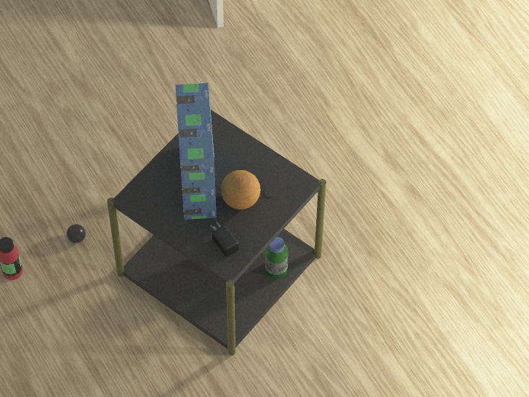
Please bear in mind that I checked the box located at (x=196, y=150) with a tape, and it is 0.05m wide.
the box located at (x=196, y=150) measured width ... 0.05m
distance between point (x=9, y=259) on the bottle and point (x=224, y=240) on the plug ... 0.42m
